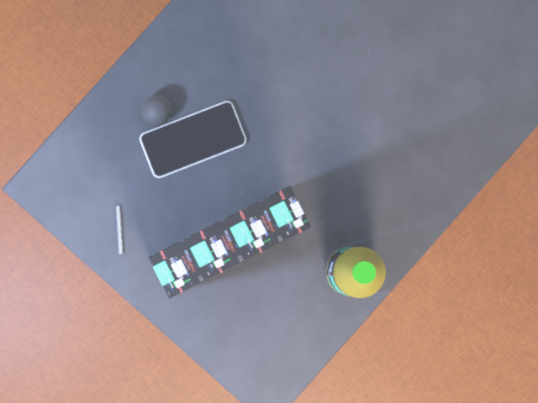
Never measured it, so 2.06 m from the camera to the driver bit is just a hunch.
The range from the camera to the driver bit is 2.3 m.
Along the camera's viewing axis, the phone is 2.3 m out.
